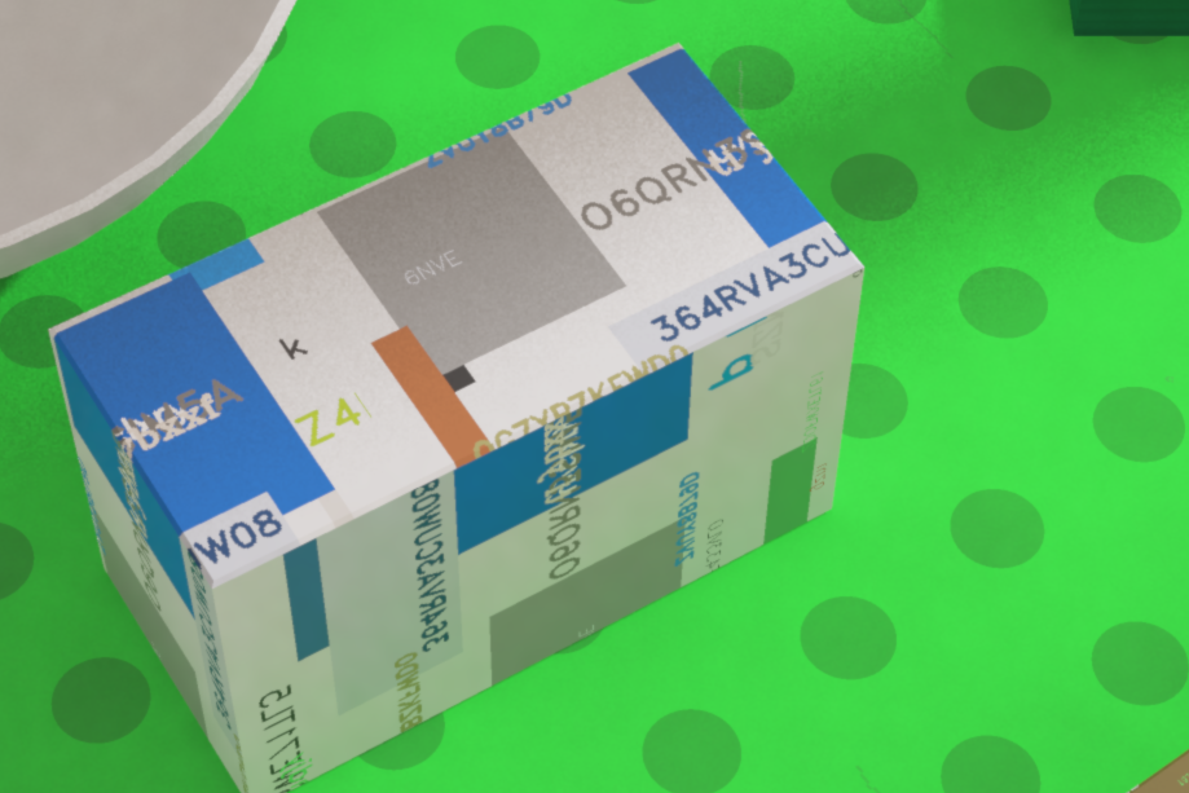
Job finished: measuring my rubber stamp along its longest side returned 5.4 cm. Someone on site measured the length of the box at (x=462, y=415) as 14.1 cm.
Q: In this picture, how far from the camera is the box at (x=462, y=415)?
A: 48.4 cm
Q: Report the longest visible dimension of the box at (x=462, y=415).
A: 14.1 cm
